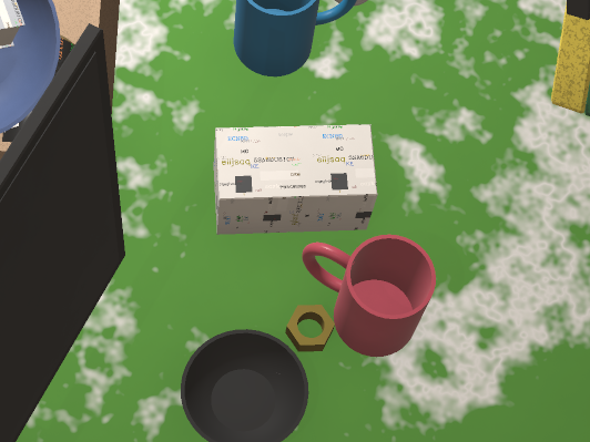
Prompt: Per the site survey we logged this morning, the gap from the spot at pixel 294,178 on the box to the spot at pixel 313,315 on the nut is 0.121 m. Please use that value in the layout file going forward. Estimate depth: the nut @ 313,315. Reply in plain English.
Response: The depth of the nut @ 313,315 is 1.217 m.

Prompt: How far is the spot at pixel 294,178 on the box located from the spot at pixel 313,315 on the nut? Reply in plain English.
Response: From the spot at pixel 294,178 on the box to the spot at pixel 313,315 on the nut it is 0.121 m.

